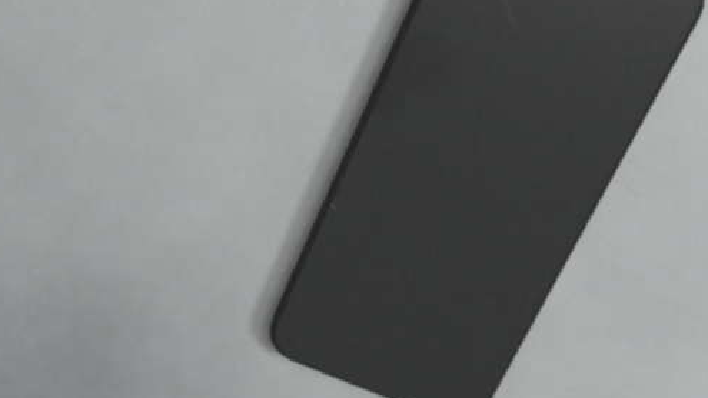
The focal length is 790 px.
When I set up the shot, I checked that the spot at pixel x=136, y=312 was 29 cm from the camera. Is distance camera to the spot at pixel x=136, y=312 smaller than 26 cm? No
